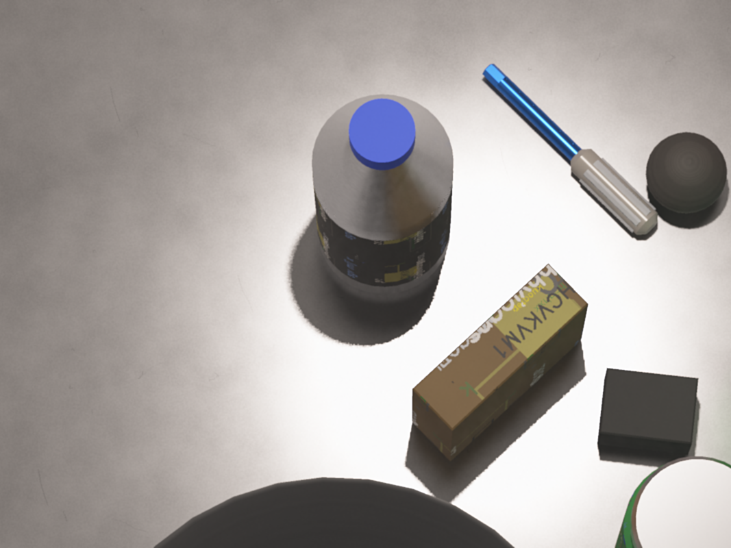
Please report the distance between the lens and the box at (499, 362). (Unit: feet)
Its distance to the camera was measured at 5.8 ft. 5.8 ft.
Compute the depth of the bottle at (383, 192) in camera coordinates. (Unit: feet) 5.6 ft.
